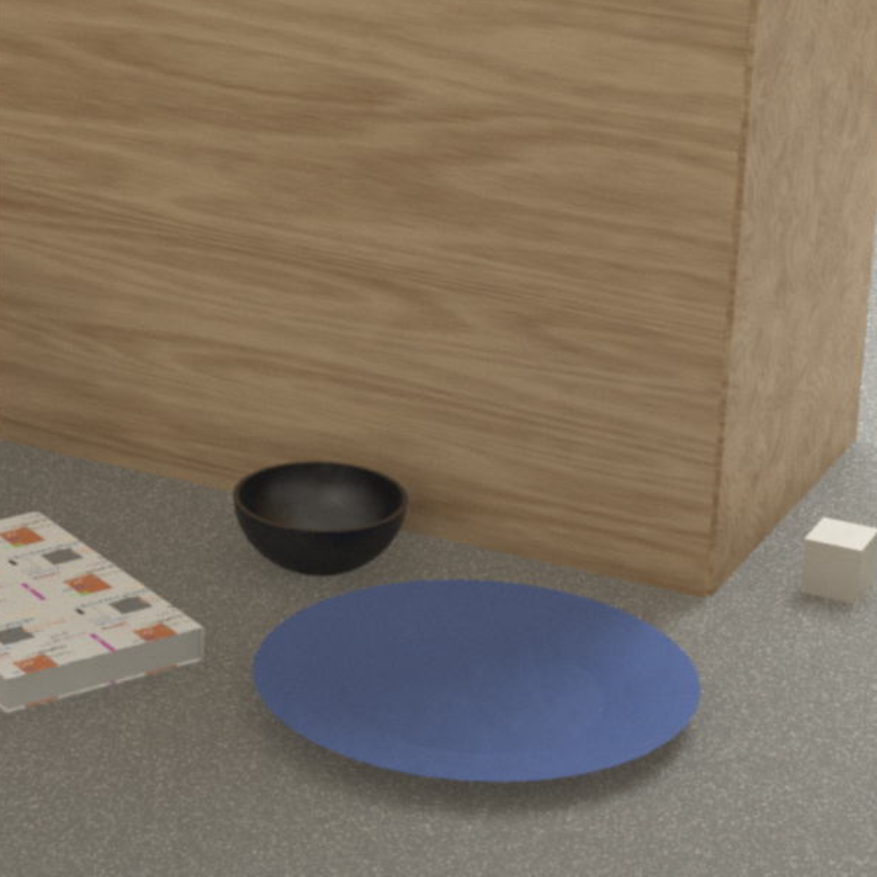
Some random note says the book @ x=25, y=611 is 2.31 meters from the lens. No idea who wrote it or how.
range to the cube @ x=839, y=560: 2.11 meters
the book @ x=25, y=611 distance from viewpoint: 2.02 meters
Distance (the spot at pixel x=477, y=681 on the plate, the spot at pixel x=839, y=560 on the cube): 0.26 meters
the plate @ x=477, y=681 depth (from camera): 1.99 meters
